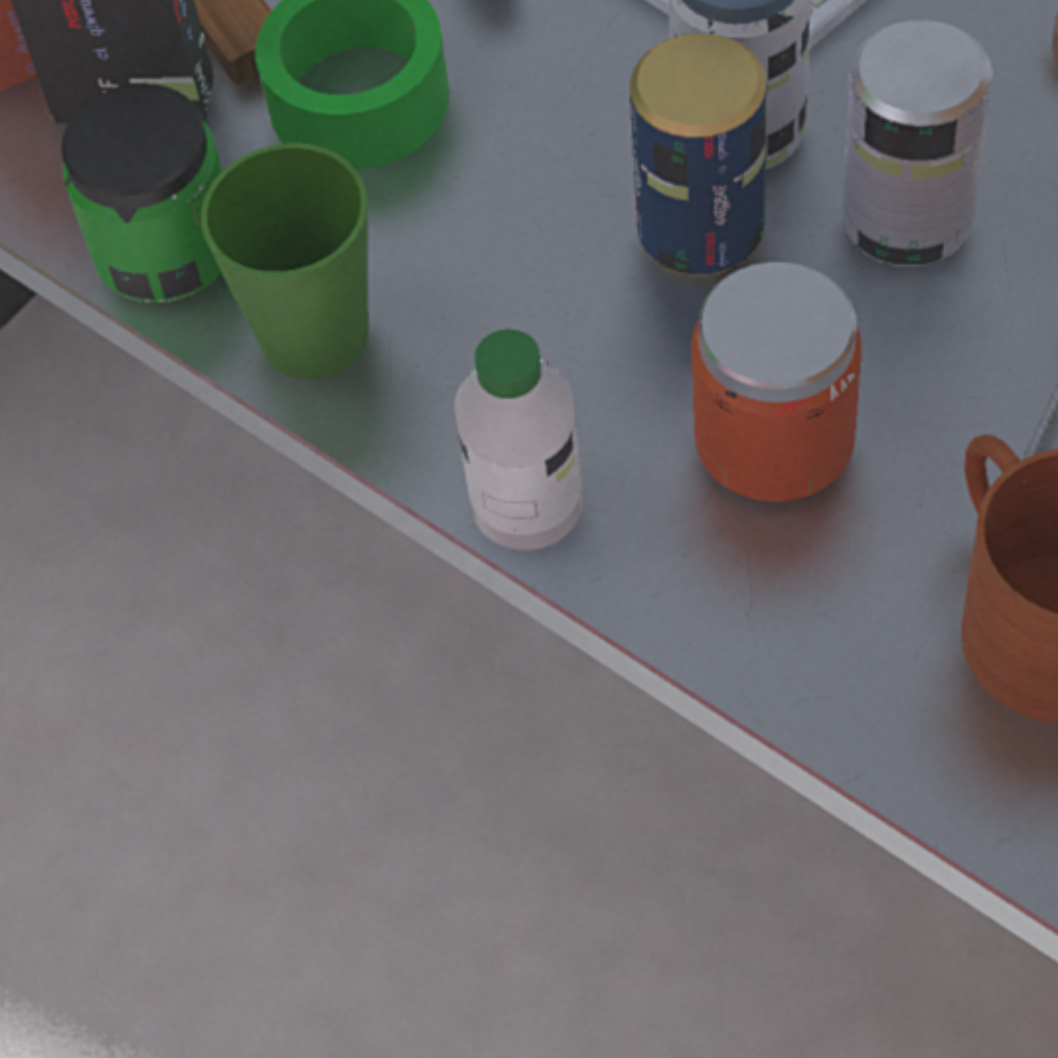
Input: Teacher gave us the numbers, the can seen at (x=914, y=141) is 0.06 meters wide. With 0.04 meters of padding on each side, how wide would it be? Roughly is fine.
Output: 0.14 meters
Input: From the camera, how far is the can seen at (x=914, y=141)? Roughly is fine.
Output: 1.13 meters
